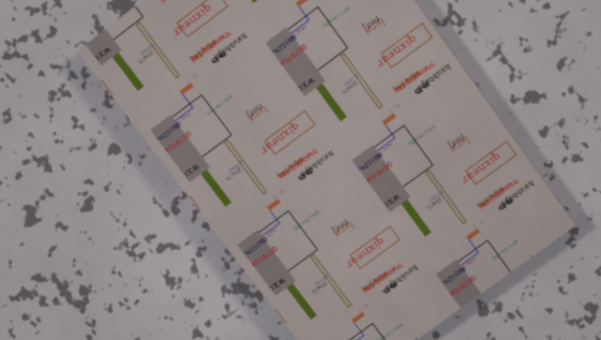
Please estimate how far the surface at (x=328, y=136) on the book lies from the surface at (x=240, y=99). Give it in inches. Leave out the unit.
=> 1.8
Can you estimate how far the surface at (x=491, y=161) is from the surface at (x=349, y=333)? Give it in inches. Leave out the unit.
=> 4.3
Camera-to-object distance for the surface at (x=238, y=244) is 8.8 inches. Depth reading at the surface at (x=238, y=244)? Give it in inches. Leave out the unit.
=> 8.8
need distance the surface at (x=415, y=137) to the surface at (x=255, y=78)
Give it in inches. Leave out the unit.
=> 3.2
